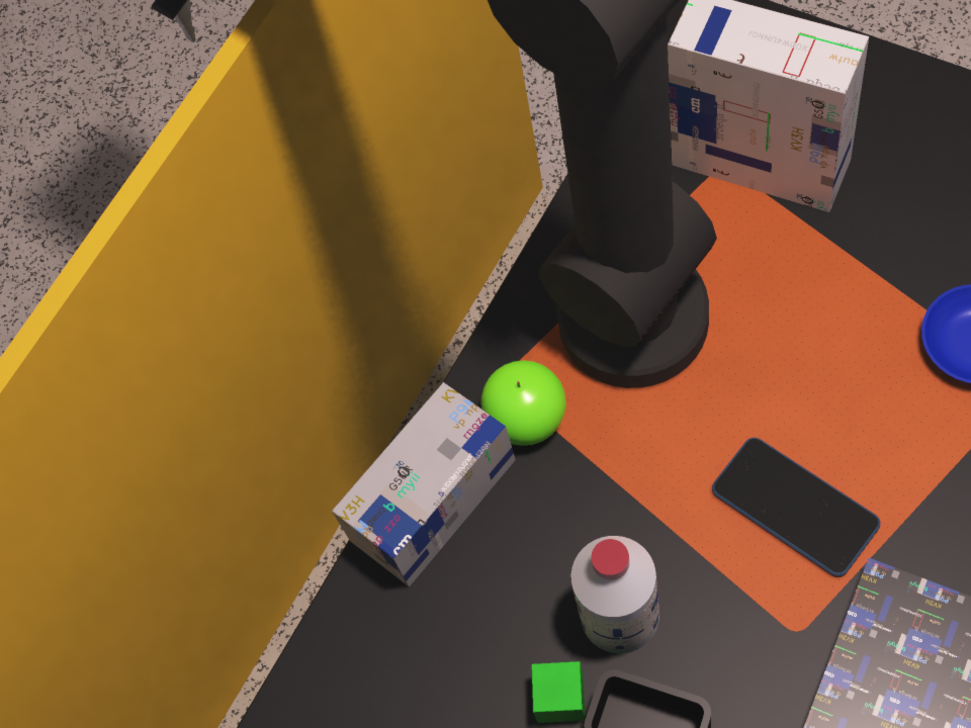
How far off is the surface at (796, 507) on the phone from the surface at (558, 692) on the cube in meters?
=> approximately 0.27 m
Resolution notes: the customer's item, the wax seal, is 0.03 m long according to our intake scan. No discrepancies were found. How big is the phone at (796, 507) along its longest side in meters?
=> approximately 0.14 m
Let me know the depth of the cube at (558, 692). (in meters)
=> approximately 1.33 m
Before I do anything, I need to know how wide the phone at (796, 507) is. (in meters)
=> approximately 0.07 m
